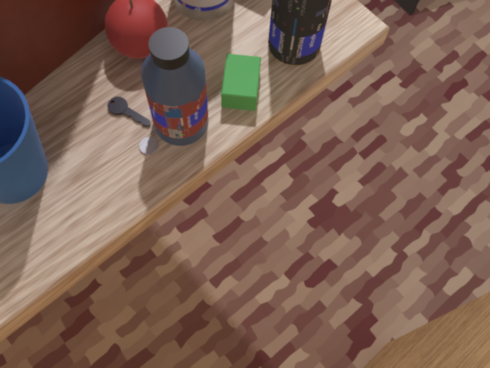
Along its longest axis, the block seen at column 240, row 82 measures 2 in.
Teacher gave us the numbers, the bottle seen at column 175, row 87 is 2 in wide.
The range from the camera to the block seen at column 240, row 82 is 20.9 in.
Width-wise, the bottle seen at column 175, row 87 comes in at 2 in.
